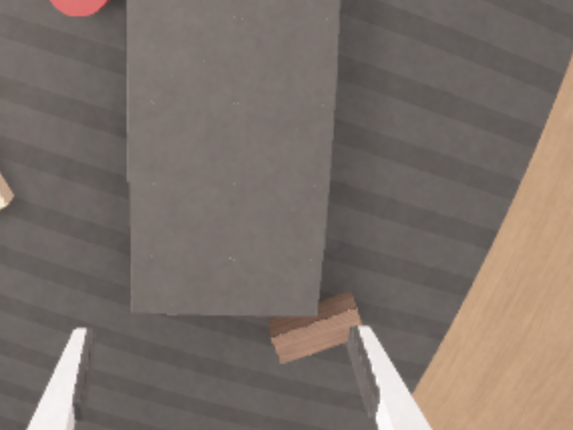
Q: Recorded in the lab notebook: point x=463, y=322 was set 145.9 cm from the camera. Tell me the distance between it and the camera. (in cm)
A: 145.9 cm
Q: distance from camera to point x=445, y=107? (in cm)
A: roughly 41.7 cm
